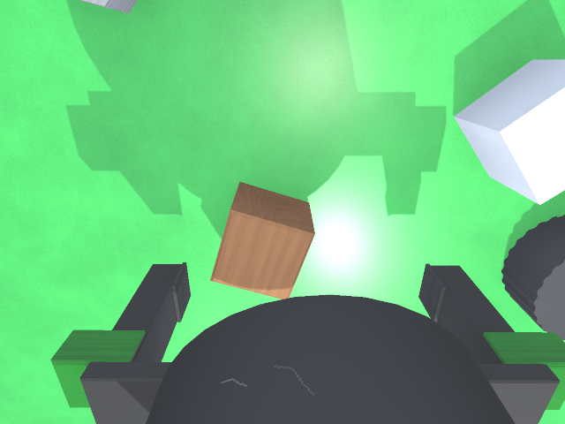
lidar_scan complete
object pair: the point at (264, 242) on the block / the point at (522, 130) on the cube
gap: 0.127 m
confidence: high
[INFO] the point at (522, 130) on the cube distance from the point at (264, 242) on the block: 0.127 m.
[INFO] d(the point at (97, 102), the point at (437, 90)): 0.186 m.
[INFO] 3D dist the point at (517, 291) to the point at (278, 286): 0.16 m.
